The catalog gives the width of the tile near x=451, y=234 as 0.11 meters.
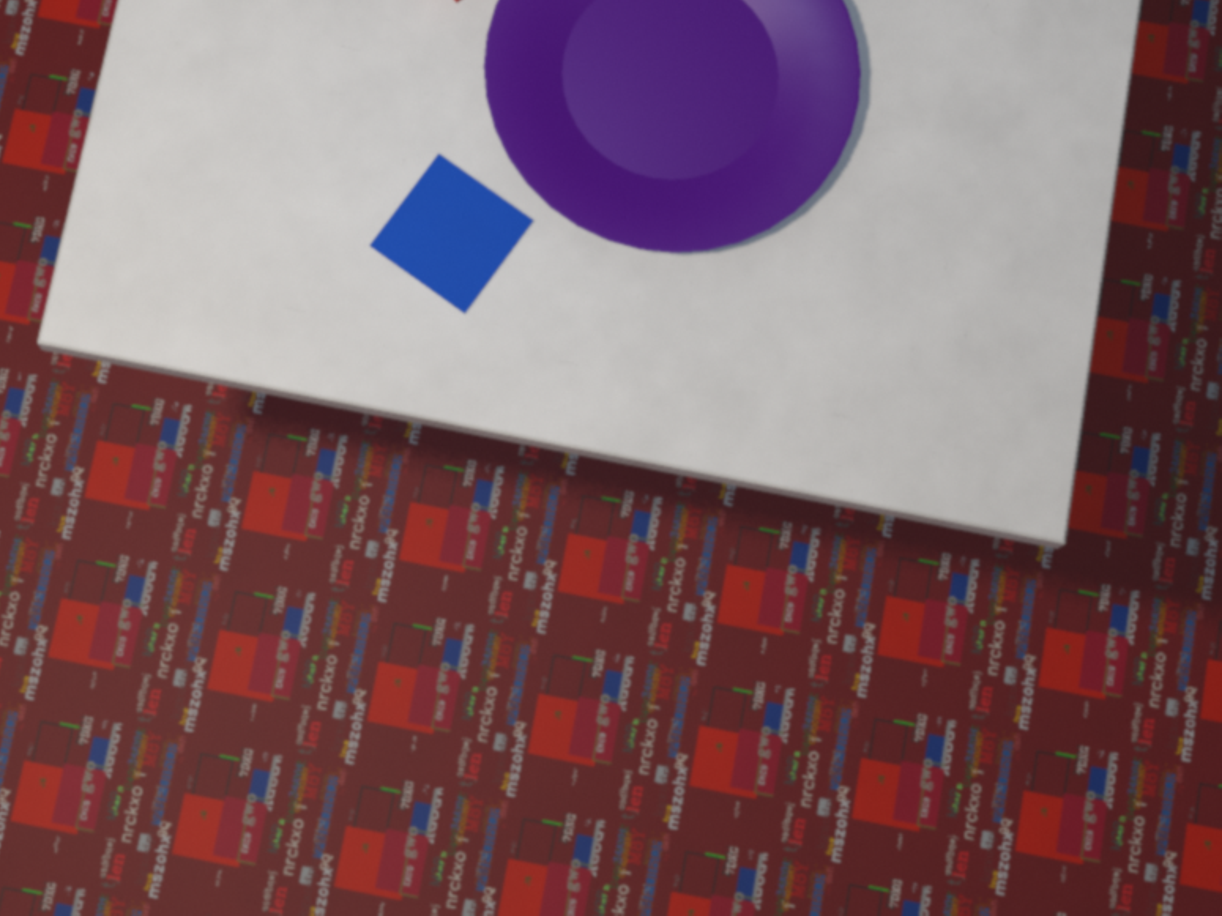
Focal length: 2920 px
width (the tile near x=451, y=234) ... 0.11 meters
